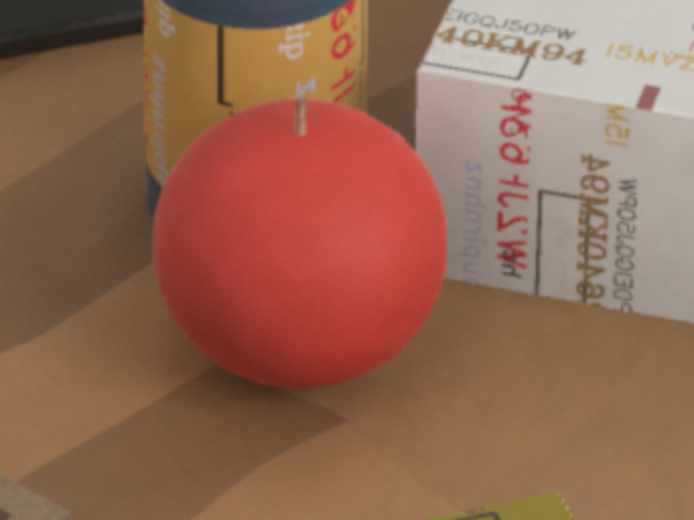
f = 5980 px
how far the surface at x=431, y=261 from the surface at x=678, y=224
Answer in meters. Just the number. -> 0.07
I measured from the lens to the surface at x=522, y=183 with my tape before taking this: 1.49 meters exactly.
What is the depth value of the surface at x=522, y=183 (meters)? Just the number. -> 1.49
